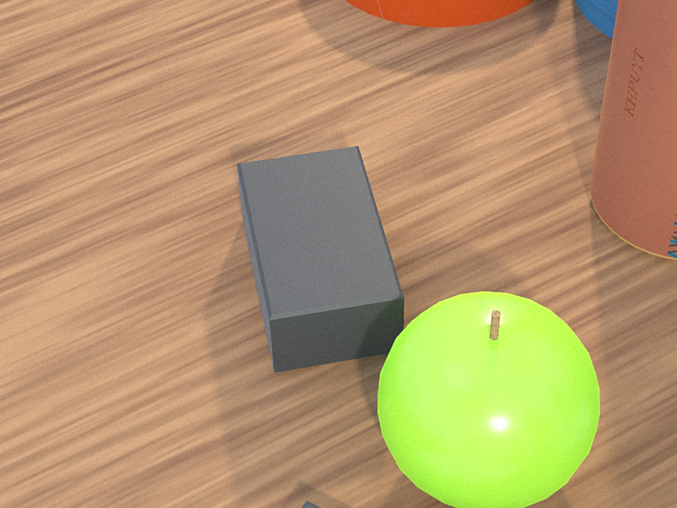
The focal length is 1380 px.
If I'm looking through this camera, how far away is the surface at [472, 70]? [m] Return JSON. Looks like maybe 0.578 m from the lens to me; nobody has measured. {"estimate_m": 0.556}
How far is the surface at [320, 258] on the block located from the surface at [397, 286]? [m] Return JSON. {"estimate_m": 0.028}
